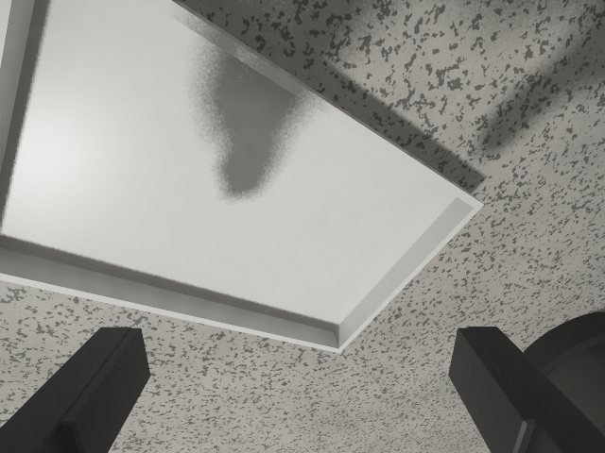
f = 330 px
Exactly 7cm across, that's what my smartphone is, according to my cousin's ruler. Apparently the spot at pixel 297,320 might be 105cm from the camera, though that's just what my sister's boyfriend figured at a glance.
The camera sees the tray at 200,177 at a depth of 12cm.
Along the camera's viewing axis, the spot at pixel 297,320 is 18cm out.
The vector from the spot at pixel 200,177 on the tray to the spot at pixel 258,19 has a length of 6cm.
